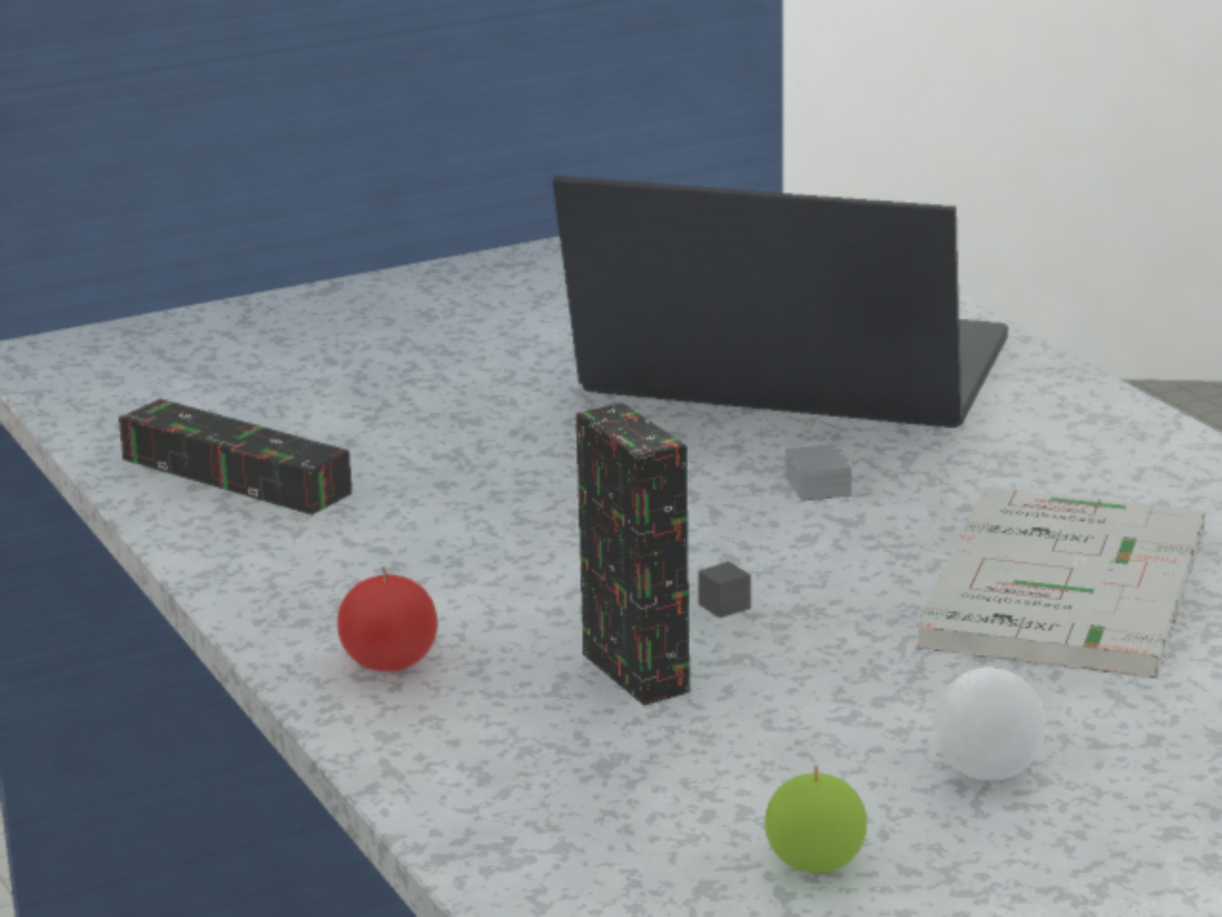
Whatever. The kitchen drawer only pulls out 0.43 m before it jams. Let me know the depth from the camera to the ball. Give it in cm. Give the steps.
Actual size ≈ 6.8 cm
Edge pixels: (934, 725), (1045, 725)
Apparent size = 1045 − 934 = 111 px
Focal length ≈ 2820 px
Distance from the camera = focal length × actual size ÷ apparent size = 2820 × 6.8 ÷ 111 = 172.8 cm
